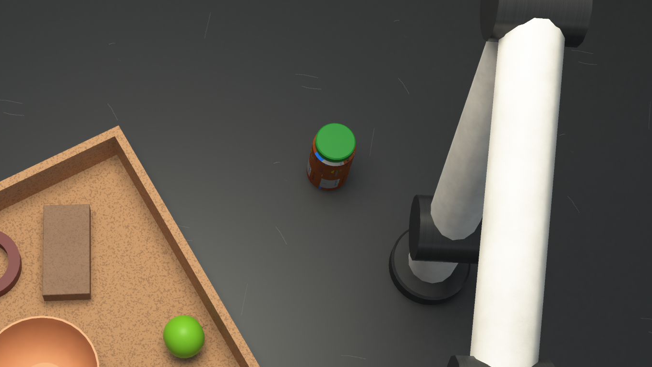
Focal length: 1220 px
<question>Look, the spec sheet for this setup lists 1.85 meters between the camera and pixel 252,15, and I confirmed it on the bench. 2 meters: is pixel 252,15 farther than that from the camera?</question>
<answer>no</answer>
